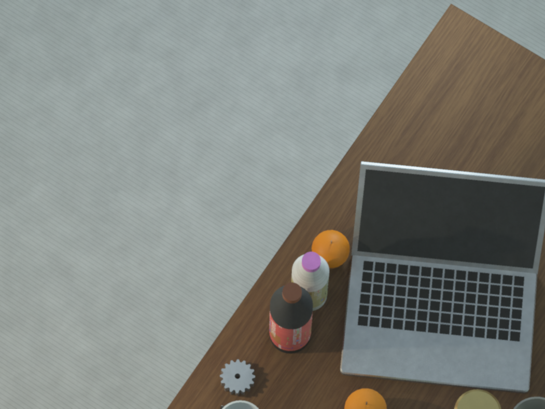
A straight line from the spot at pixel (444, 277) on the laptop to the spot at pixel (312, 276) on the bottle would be 0.25 meters long.
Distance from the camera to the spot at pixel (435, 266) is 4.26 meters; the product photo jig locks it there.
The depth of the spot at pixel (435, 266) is 4.26 meters.
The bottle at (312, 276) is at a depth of 4.12 meters.
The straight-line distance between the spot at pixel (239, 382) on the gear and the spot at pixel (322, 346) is 0.15 meters.
